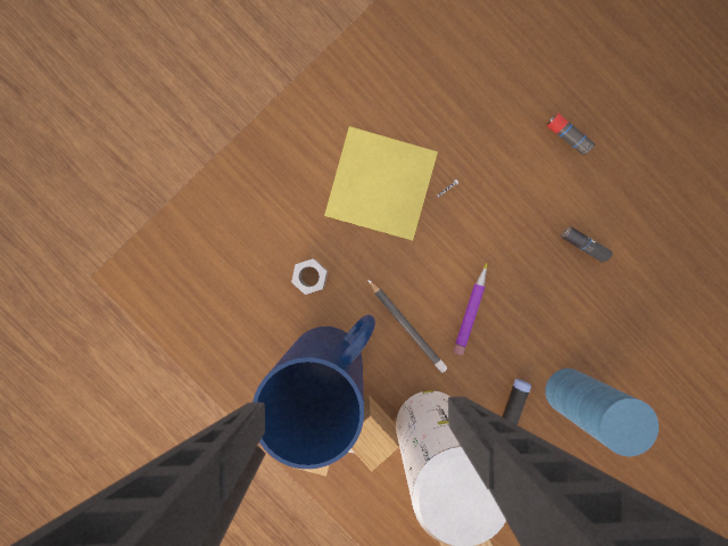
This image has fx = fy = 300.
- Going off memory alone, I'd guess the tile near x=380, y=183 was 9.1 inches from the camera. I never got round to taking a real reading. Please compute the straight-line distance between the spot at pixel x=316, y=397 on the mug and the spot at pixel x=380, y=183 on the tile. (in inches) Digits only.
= 9.3
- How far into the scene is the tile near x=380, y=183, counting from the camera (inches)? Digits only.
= 12.6
